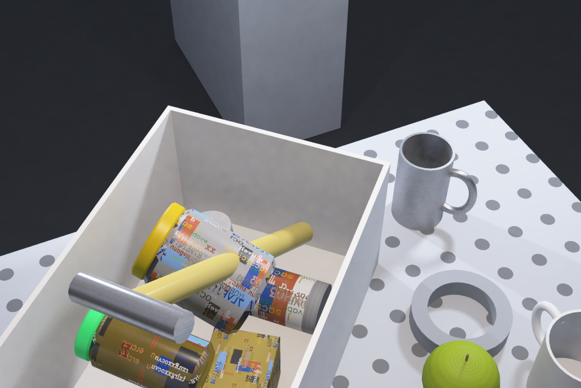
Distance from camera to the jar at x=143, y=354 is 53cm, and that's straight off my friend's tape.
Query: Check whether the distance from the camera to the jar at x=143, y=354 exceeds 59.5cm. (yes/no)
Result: no
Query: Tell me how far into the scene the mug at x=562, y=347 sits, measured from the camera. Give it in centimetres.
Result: 63cm from the camera.
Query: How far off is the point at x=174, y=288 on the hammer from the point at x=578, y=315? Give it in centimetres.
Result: Straight line: 30cm.
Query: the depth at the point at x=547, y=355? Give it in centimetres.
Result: The depth is 57.5cm.
